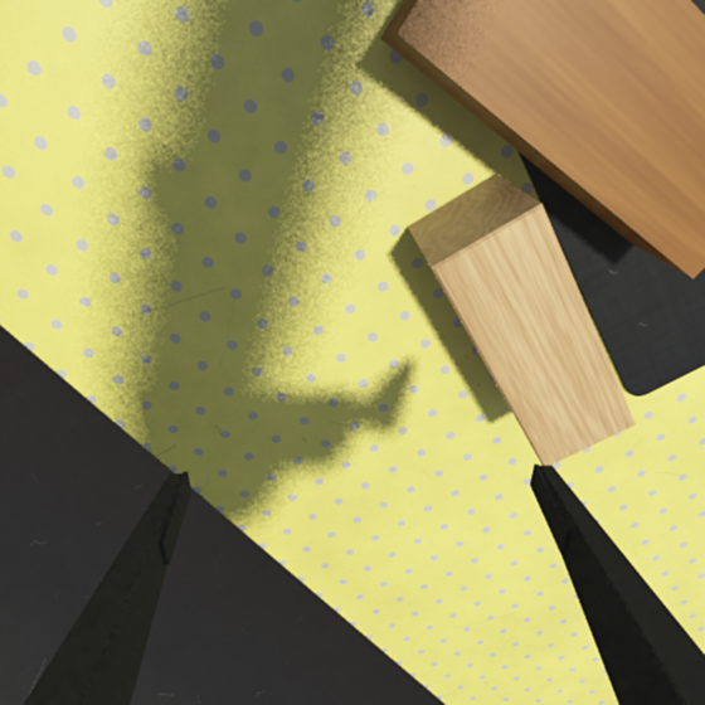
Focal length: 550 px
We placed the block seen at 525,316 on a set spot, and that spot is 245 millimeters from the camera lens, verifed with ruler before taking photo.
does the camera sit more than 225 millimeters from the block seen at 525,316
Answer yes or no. yes
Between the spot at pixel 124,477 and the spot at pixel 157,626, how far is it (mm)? 142
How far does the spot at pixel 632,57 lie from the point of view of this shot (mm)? 205
